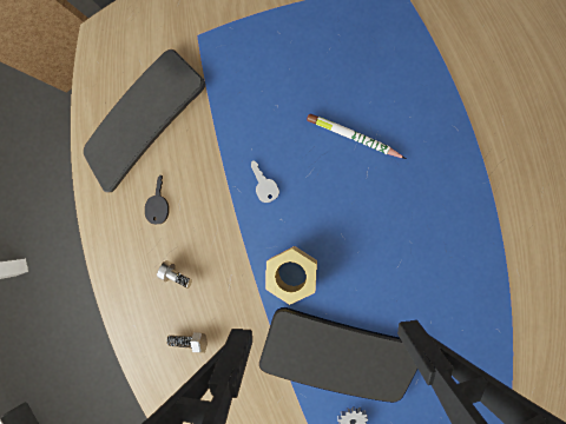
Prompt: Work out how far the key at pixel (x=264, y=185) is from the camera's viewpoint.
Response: 231 millimetres

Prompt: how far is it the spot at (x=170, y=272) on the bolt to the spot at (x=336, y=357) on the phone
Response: 164 millimetres

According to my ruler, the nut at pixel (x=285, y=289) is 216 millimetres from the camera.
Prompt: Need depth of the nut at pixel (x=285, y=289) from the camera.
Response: 216 millimetres

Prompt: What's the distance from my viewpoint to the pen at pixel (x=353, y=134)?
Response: 217 millimetres

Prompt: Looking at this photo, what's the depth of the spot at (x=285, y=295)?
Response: 210 millimetres

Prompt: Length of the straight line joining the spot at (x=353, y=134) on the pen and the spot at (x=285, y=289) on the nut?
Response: 136 millimetres

